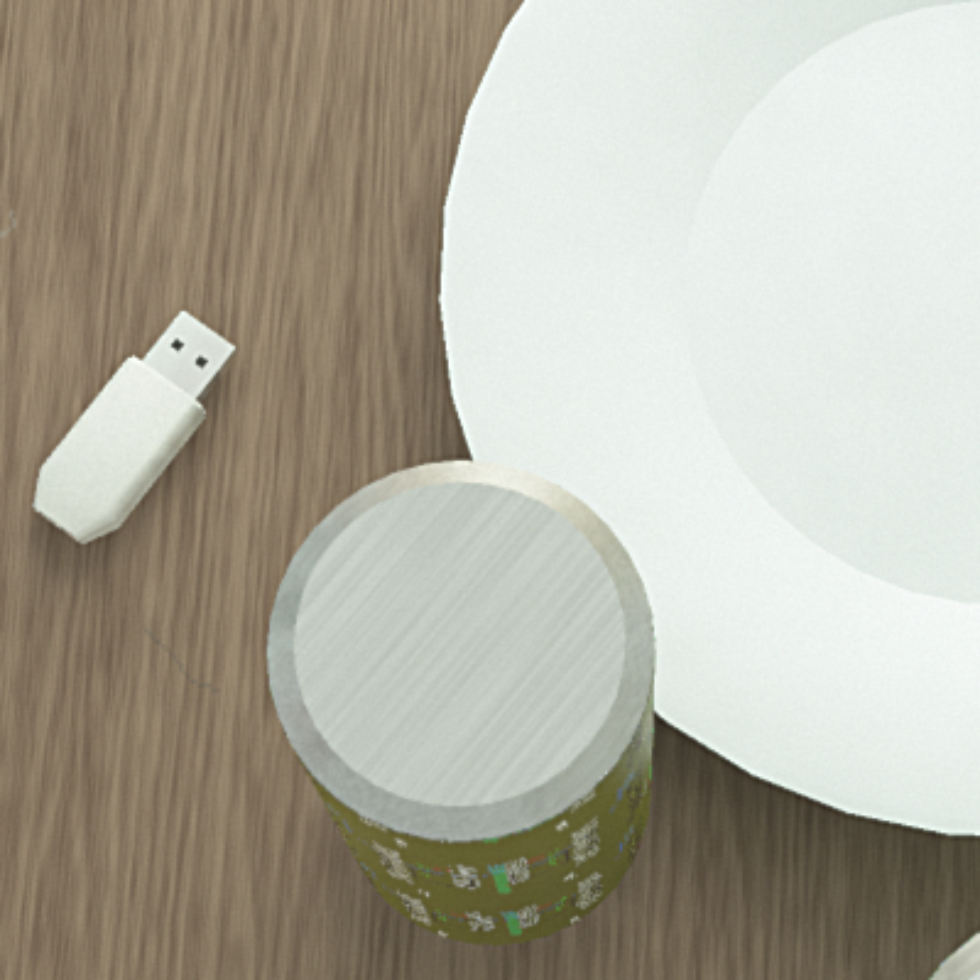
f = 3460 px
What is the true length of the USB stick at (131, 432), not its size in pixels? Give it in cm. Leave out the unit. 4.4
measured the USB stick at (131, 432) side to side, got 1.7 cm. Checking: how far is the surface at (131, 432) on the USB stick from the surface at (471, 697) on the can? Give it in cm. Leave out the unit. 15.9
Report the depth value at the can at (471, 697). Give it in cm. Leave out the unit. 47
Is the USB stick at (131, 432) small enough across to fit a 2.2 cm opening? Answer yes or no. yes
